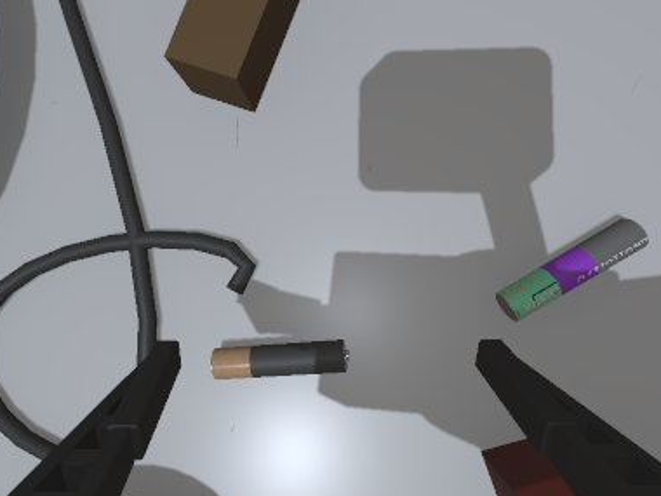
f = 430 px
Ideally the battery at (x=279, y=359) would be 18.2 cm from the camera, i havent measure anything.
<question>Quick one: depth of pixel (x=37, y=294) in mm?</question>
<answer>around 154 mm</answer>
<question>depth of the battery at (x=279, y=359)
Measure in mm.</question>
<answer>around 134 mm</answer>
